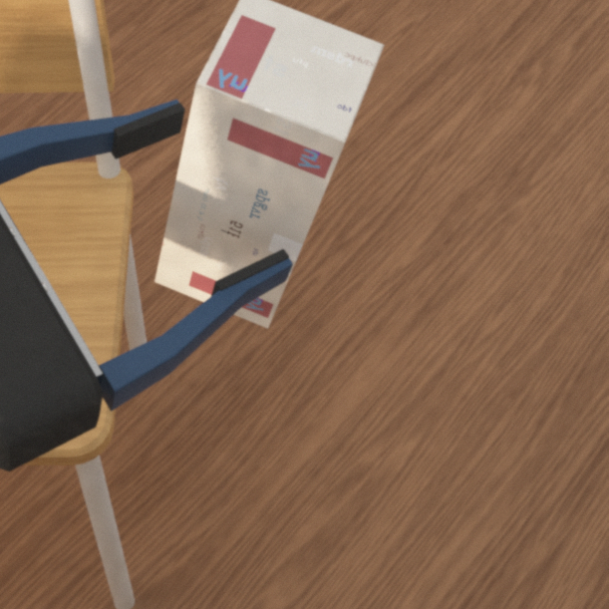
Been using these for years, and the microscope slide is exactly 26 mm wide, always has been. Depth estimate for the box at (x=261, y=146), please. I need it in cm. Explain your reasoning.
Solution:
Real size ≈ 7.2 cm
Edge pixels: (186, 130), (326, 186)
Size in the image = √((326 - 186)² + (186 - 130)²) = 151 px
Focal length ≈ 1130 px
Depth = focal length · real size / size in the image = 1130 · 7.2 / 151 = 53.9 cm
